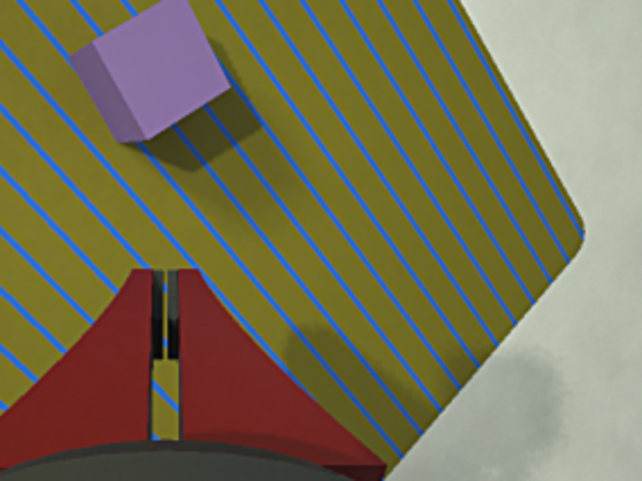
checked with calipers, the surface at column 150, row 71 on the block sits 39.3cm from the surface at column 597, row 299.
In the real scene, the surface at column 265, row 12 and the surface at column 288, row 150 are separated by 7.5cm, point to point.
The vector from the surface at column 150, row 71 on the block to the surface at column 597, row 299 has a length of 39.3cm.
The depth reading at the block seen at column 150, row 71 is 28.7cm.
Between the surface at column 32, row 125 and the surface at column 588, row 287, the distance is 41.2cm.
